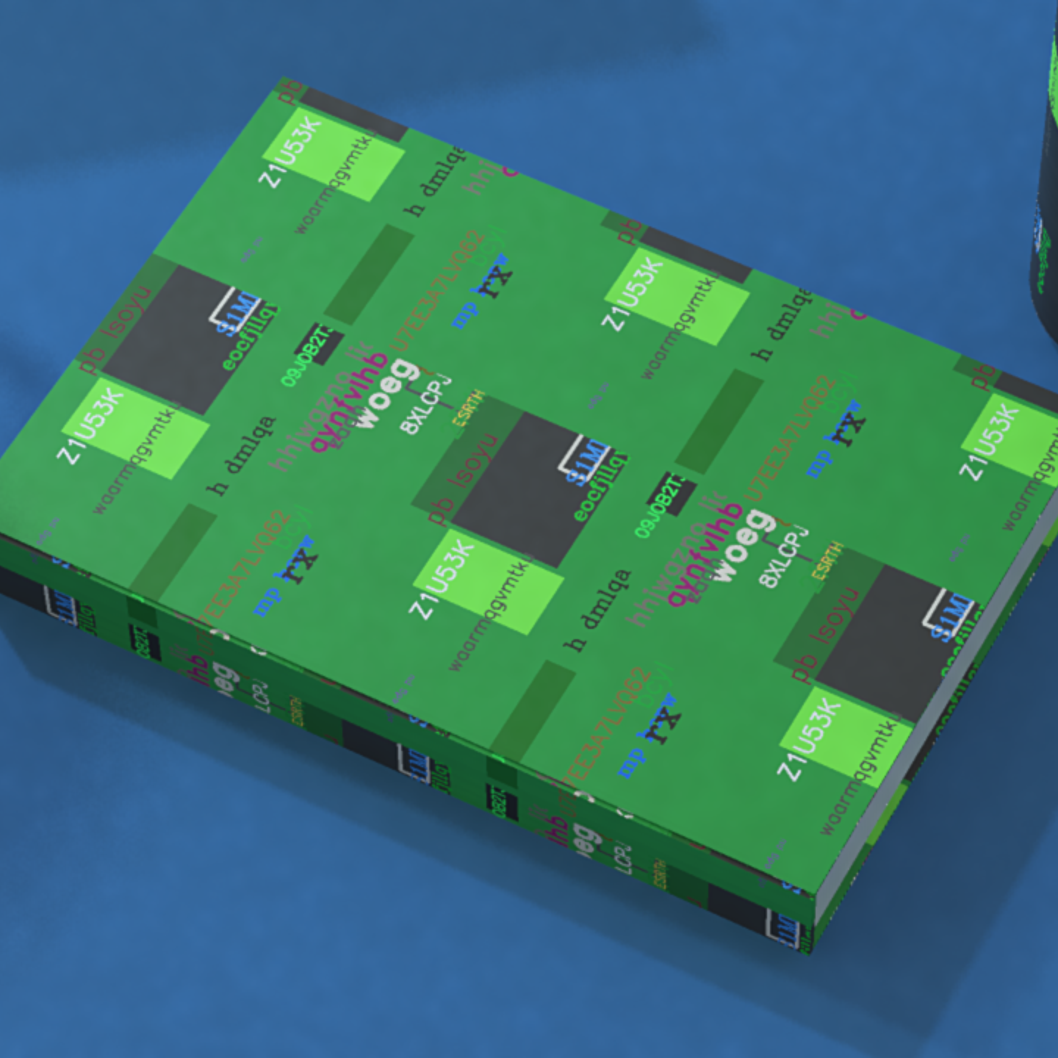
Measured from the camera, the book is 121 cm away.
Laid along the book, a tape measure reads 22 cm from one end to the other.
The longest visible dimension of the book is 22 cm.
